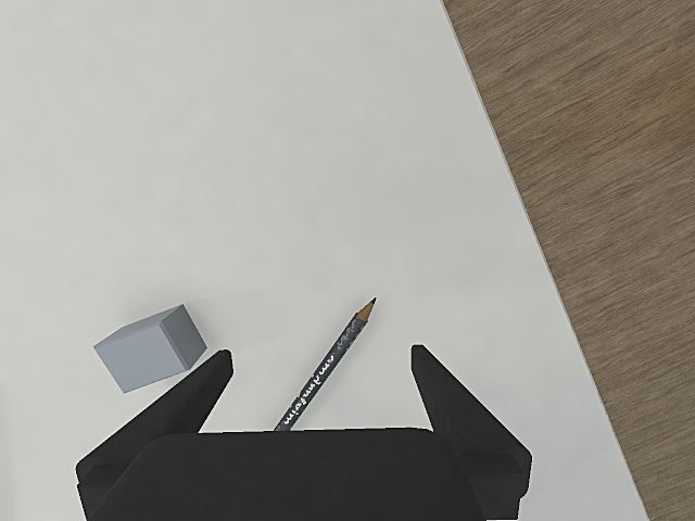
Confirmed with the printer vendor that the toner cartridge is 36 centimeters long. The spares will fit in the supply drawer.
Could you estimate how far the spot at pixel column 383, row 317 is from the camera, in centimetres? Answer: About 17.1 centimeters.
